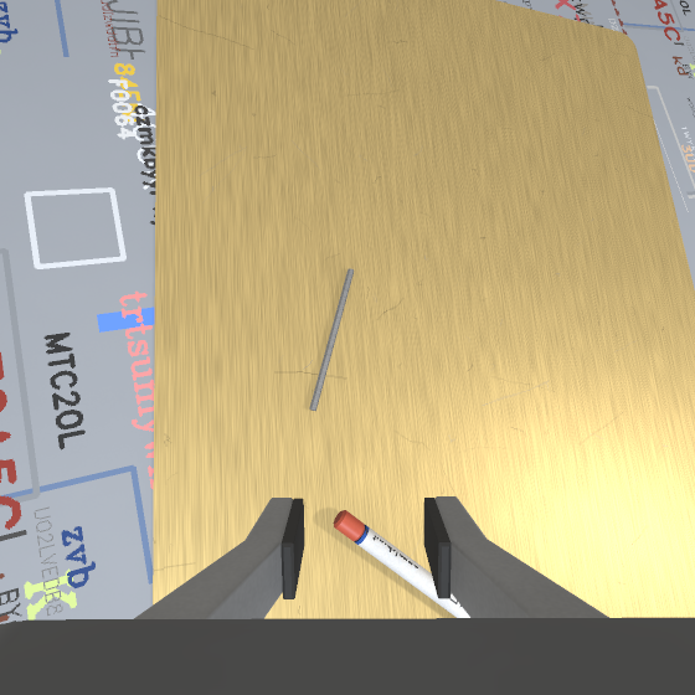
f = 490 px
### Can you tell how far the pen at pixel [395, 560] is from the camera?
7.7 inches.

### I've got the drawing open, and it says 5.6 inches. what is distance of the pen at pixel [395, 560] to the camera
5.6 inches.

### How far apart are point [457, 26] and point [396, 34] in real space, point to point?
1.2 inches.

